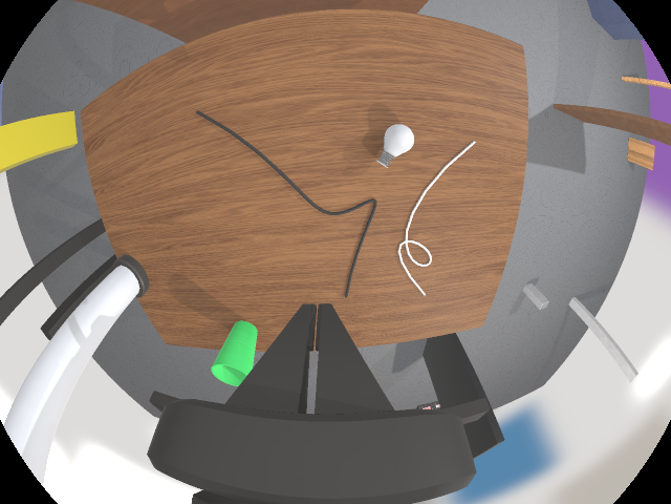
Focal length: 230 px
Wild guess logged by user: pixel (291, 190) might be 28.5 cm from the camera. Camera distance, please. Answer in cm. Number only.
28.4
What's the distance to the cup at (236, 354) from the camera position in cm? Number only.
31.7
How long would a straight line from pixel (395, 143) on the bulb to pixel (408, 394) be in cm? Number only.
281
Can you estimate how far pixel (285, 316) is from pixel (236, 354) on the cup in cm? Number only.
10.8
